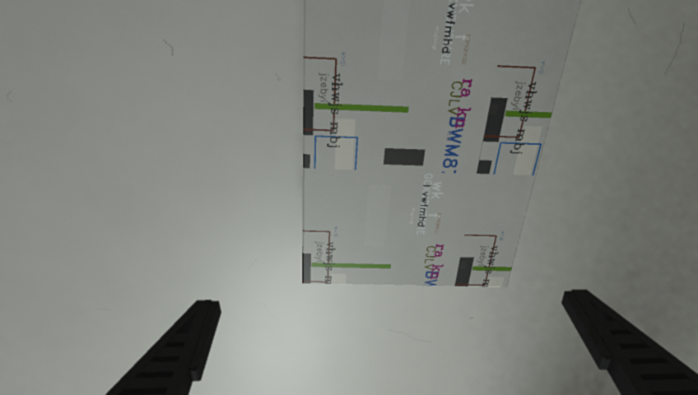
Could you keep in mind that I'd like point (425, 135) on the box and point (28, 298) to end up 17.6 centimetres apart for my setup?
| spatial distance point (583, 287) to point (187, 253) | 24.6 centimetres |
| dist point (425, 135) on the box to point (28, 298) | 26 centimetres |
